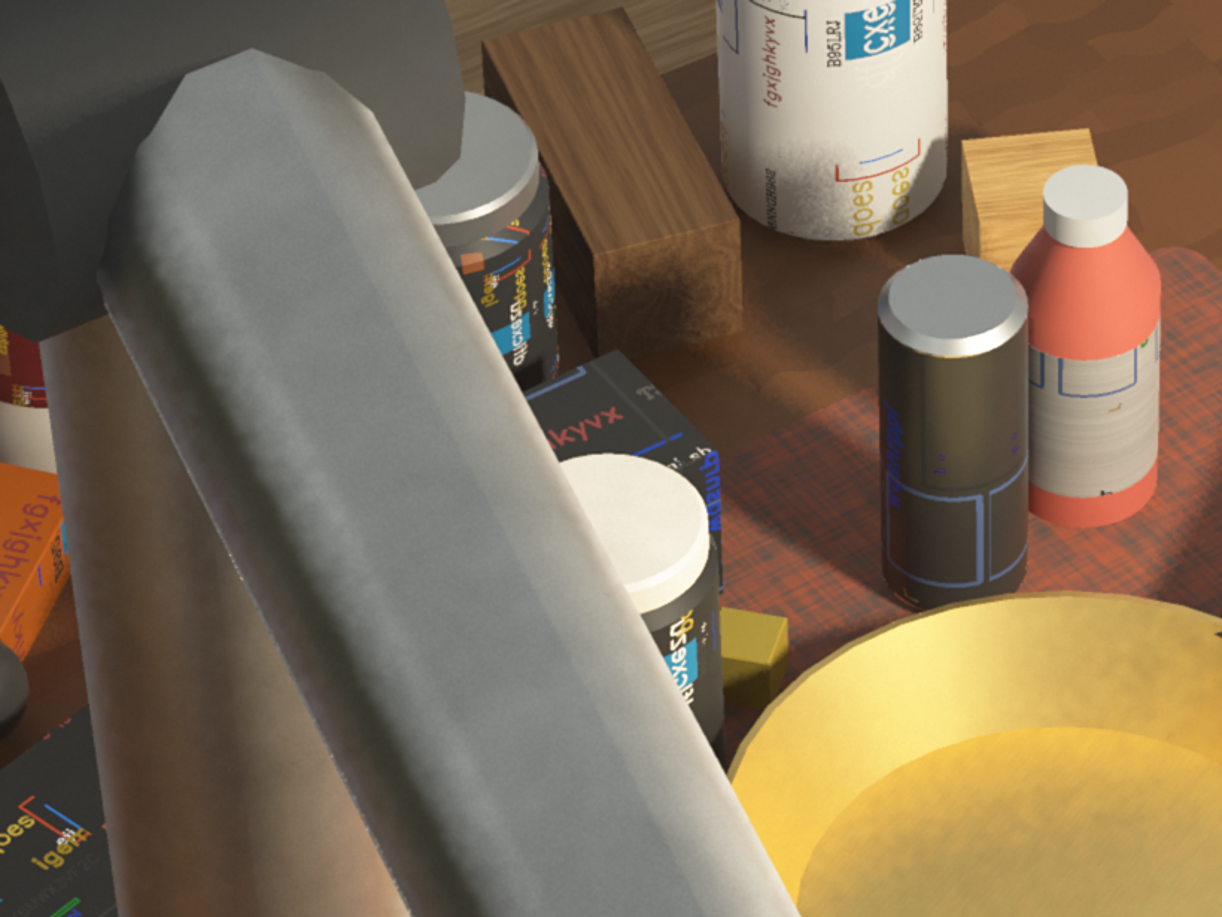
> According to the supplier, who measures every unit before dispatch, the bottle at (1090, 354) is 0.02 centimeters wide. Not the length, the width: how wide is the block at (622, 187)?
6 centimeters
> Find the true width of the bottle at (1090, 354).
Roughly 5 centimeters. The 0.02 centimeters figure must have the wrong number or unit.
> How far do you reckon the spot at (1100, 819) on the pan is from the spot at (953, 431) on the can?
15 centimeters
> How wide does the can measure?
5 centimeters
